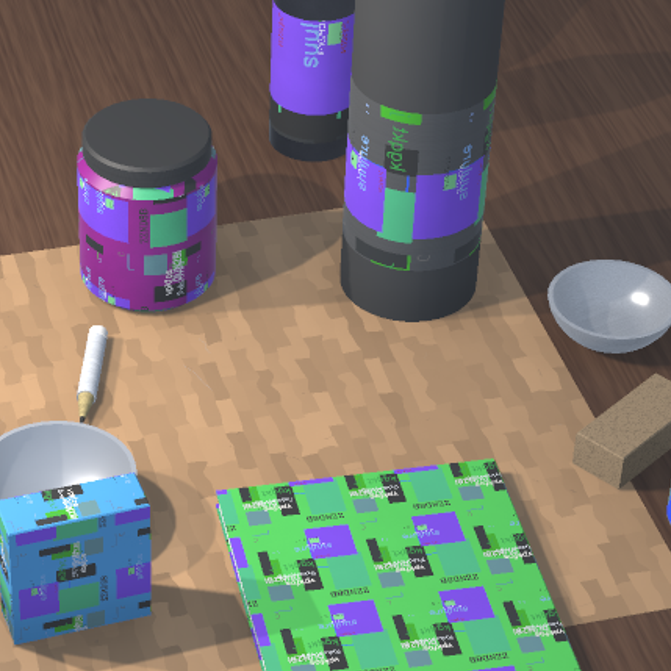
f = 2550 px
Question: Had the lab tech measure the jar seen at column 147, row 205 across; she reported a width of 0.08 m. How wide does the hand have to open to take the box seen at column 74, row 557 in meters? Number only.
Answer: 0.08

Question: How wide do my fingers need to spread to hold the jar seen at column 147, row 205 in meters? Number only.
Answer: 0.08

